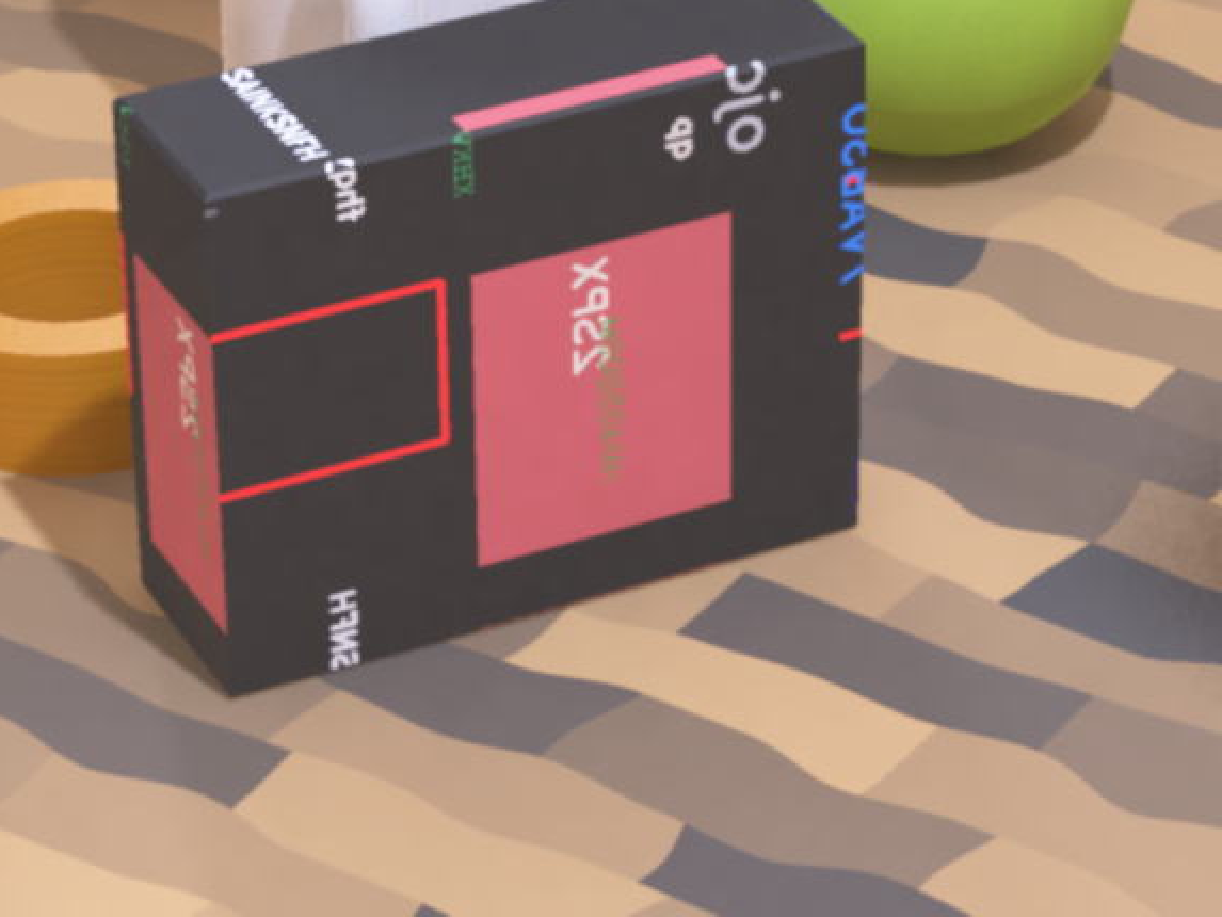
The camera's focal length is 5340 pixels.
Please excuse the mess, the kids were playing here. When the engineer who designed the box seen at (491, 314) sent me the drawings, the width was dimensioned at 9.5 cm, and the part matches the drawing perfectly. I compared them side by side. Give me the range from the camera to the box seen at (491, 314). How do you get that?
Actual span = 9.5 cm (as stated)
Opposite edges: (131, 407), (863, 238)
Span in the image = √((863 - 131)² + (407 - 238)²) = 751 px
Distance from the camera = focal length · actual span / span in the image = 5340 · 9.5 / 751 = 67.5 cm
